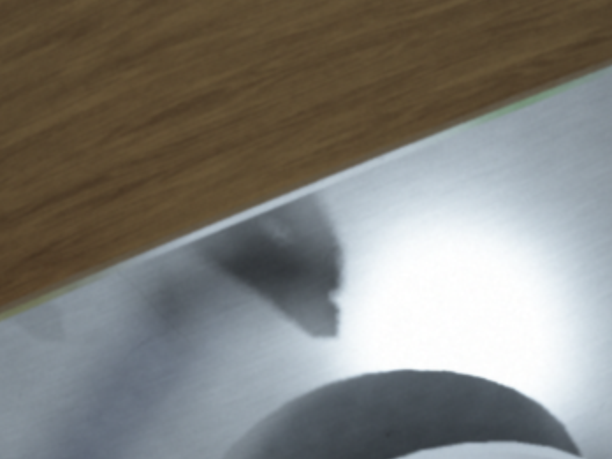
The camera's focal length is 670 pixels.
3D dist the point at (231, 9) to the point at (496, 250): 890 mm
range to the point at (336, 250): 194 mm
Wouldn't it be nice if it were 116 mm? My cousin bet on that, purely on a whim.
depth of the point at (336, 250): 194 mm
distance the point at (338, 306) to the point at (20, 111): 952 mm
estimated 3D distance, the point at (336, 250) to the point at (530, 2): 984 mm
